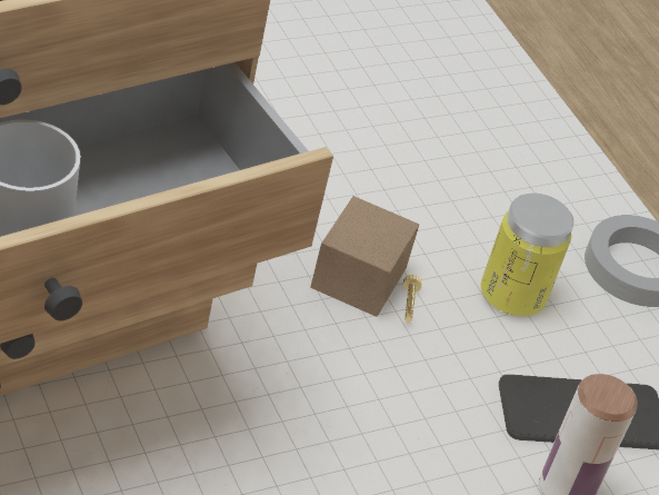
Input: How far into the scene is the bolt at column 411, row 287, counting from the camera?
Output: Estimated at 1.64 meters.
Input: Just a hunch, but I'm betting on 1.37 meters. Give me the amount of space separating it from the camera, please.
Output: It's about 1.64 meters away.
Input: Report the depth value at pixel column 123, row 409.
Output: Approximately 1.48 meters.
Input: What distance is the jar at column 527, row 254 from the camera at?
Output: That's 1.59 meters.
